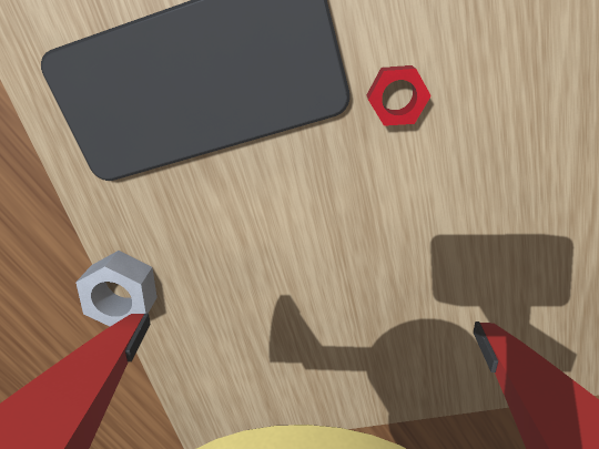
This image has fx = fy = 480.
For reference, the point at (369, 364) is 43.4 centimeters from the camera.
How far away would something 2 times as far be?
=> 86.8 centimeters
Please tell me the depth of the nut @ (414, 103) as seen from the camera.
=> 32.2 centimeters
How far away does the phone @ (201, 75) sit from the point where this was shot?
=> 32.5 centimeters
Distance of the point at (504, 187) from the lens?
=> 35.9 centimeters
